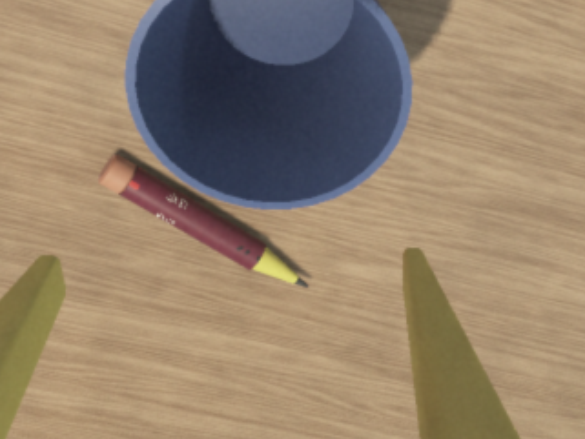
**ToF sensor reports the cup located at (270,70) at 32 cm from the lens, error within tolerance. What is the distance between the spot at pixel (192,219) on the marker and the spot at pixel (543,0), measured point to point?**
16.5 cm

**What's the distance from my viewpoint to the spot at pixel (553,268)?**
38.3 cm

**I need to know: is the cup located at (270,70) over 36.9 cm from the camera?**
no

